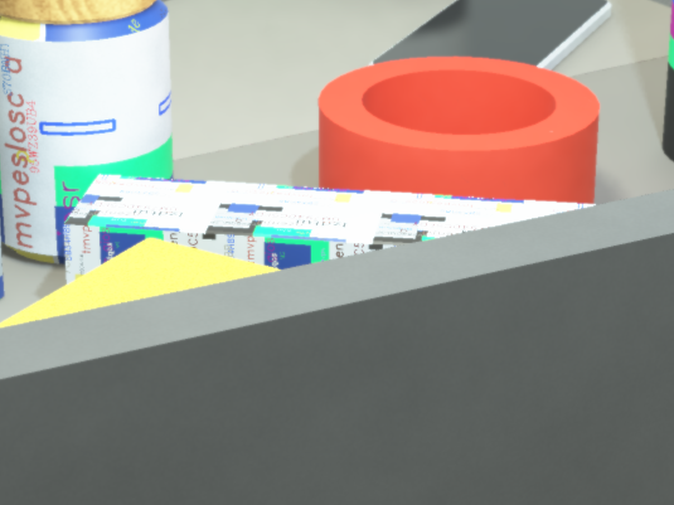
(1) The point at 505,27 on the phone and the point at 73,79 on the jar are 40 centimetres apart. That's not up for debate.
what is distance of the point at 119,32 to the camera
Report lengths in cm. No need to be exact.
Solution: The depth is 88 centimetres.
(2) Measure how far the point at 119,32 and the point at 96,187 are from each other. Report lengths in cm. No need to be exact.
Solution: 7 centimetres
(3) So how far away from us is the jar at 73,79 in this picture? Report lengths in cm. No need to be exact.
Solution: The camera is 88 centimetres from the jar at 73,79.
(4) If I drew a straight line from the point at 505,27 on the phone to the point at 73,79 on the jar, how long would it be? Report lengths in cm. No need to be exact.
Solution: It comes to 40 centimetres.
